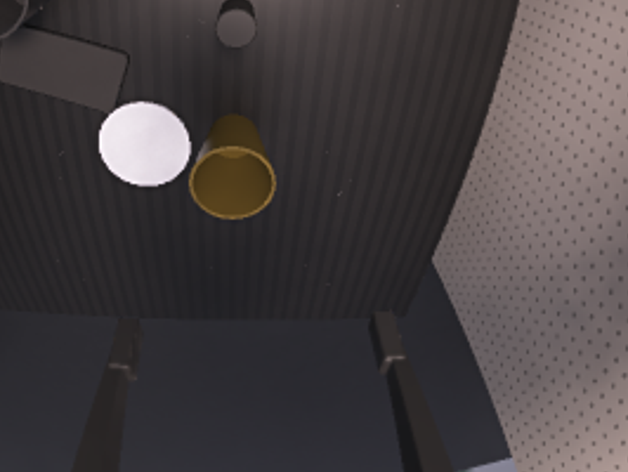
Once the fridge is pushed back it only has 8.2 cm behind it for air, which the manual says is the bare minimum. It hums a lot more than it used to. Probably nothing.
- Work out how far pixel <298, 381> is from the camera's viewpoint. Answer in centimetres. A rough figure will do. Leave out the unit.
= 203
